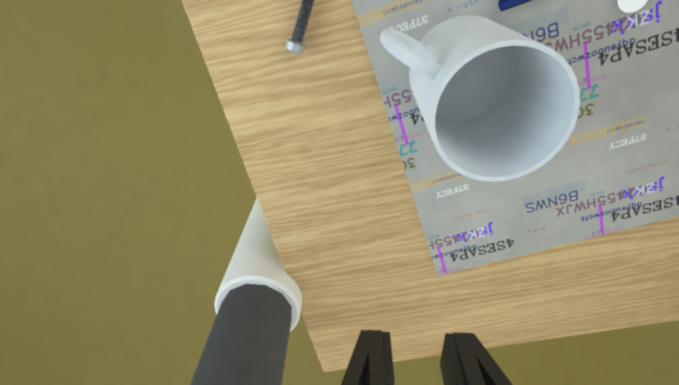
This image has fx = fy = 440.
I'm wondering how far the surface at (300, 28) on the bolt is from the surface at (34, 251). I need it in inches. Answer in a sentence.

The surface at (300, 28) on the bolt and the surface at (34, 251) are 68.4 in apart.

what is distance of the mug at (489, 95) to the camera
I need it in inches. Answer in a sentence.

The mug at (489, 95) is at a depth of 14.2 in.

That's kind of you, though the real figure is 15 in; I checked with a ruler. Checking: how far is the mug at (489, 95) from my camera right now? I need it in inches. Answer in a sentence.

The range from the camera to the mug at (489, 95) is 15 in.

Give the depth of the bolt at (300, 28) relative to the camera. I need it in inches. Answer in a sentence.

The depth of the bolt at (300, 28) is 14 in.

